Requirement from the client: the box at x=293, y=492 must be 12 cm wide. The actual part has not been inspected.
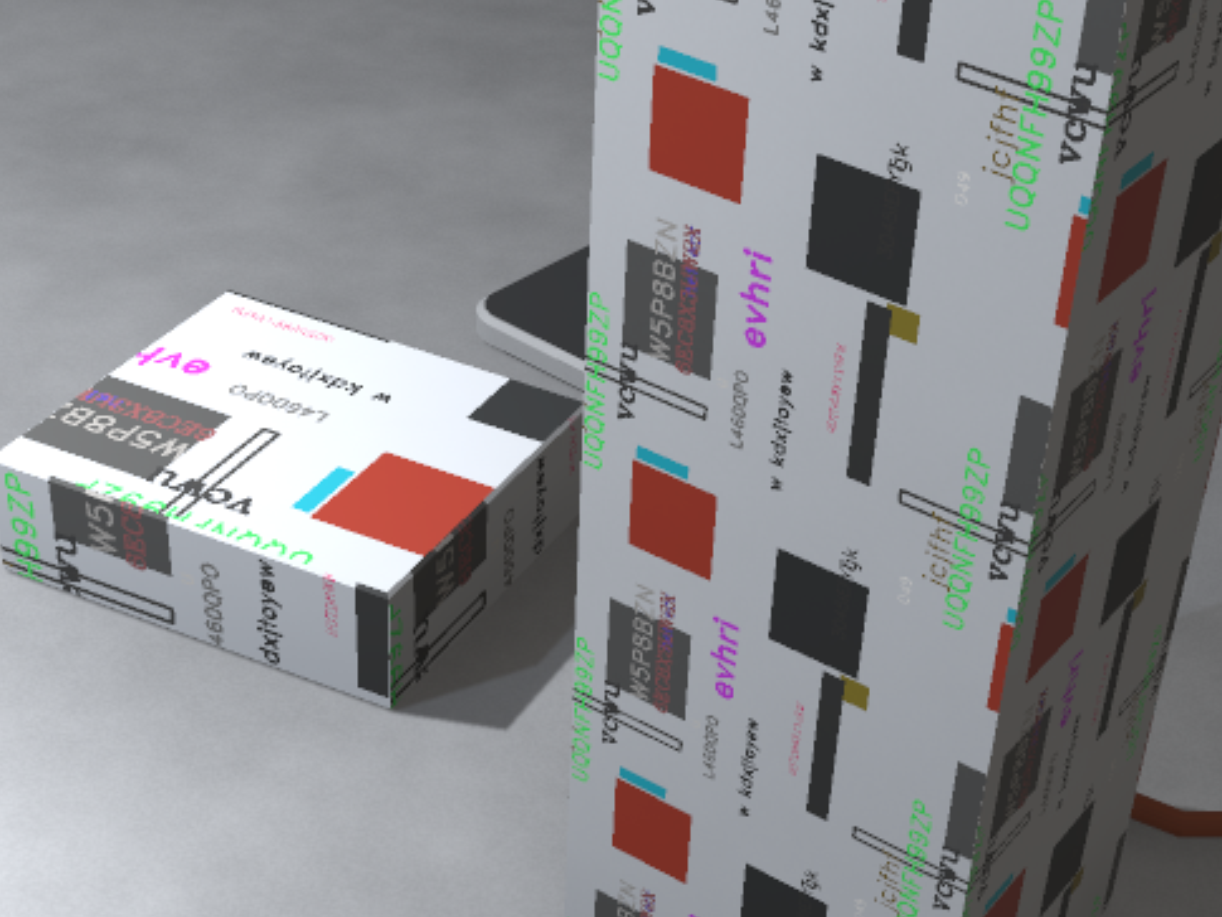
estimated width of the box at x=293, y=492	9.7 cm
